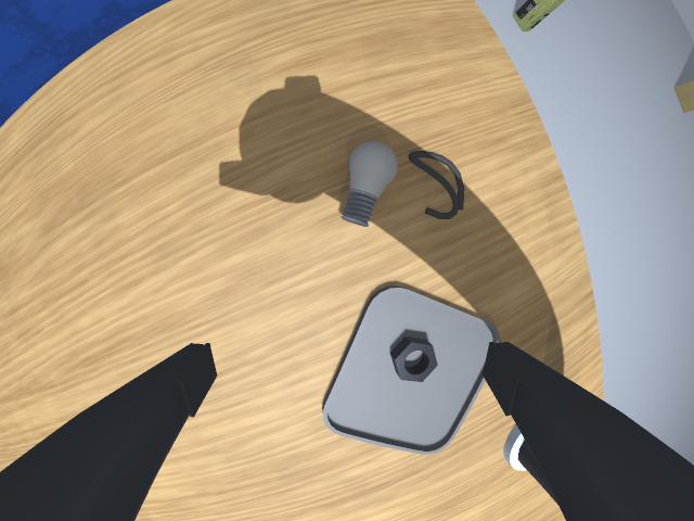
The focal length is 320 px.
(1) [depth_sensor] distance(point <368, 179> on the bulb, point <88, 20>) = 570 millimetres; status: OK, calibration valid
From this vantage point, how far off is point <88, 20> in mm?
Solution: 307 millimetres
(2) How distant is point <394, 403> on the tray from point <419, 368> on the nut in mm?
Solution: 48 millimetres
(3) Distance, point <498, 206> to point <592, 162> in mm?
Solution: 1496 millimetres
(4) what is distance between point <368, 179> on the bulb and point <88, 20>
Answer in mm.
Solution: 570 millimetres
